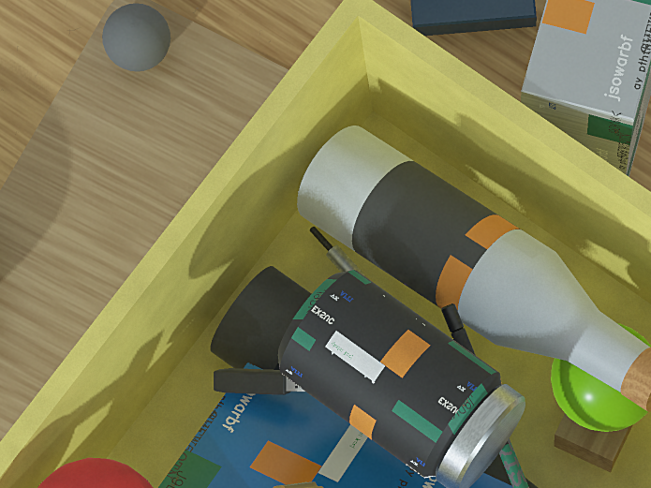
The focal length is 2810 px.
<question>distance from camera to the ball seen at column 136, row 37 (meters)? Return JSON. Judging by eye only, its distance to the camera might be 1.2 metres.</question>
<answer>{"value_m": 1.63}</answer>
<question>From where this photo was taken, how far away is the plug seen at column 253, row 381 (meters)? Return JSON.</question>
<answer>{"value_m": 1.53}</answer>
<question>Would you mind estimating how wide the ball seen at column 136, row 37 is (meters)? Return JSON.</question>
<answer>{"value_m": 0.04}</answer>
